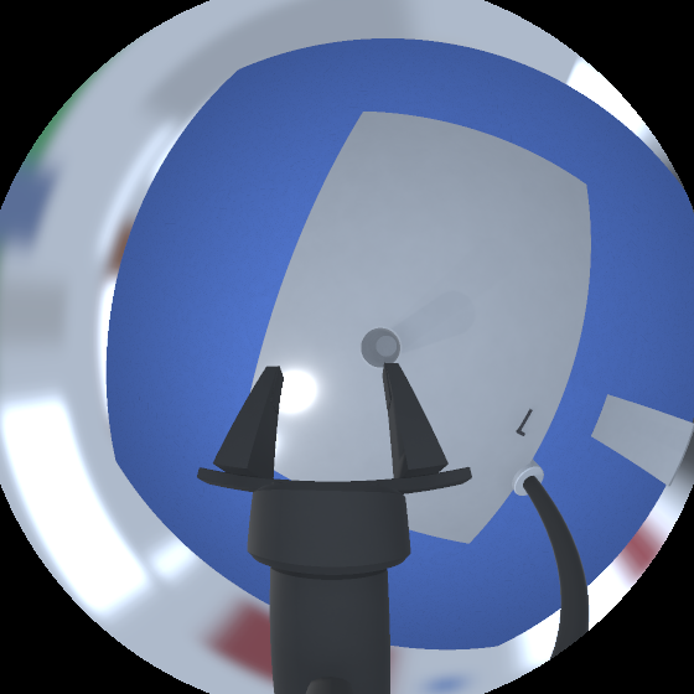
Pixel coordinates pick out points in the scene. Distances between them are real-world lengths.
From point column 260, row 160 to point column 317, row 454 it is 2.397 m.
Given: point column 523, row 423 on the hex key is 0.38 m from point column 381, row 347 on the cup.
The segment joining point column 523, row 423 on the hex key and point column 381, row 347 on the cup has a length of 0.38 m.
